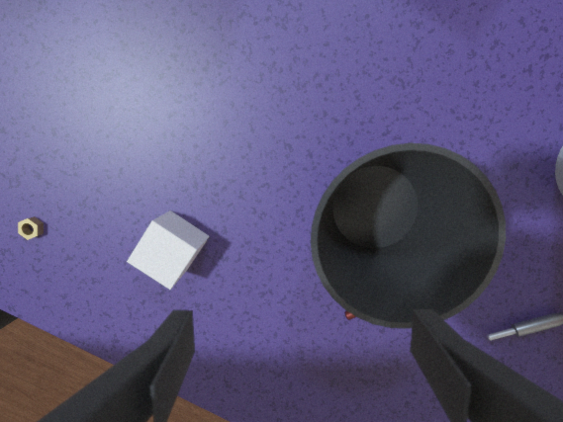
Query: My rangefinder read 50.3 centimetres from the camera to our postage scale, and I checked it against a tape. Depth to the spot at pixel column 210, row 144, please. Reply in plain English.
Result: The z-distance from the camera to the spot at pixel column 210, row 144 is 24.1 centimetres.
